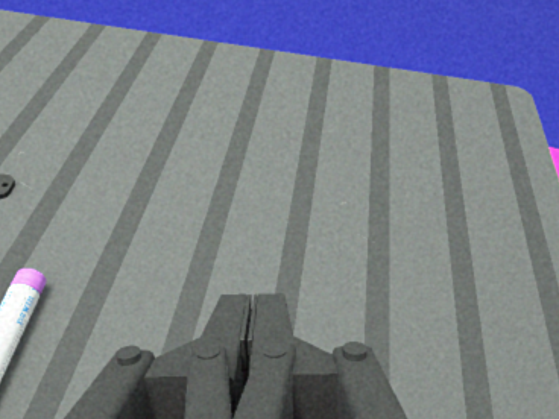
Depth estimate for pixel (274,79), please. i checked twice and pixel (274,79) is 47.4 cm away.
That's 47.4 cm.

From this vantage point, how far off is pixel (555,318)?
31.8 cm.

